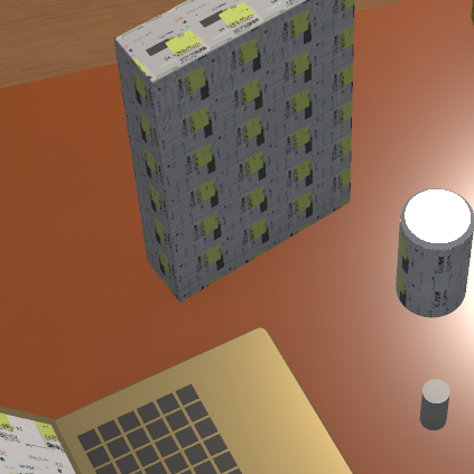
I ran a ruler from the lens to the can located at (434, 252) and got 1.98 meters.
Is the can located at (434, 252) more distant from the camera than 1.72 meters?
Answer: yes
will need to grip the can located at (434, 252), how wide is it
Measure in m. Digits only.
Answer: 0.08
